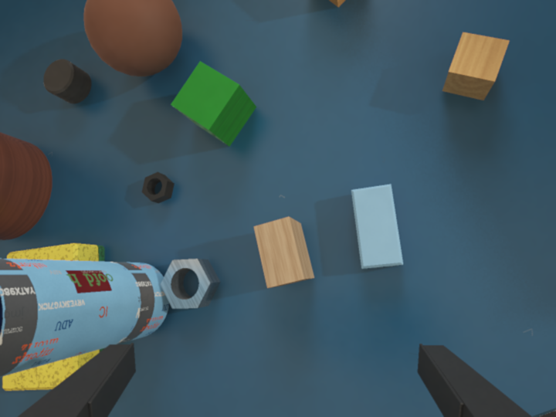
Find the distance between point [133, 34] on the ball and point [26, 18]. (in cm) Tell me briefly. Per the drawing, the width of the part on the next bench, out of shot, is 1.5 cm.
Somewhere around 18.6 cm.
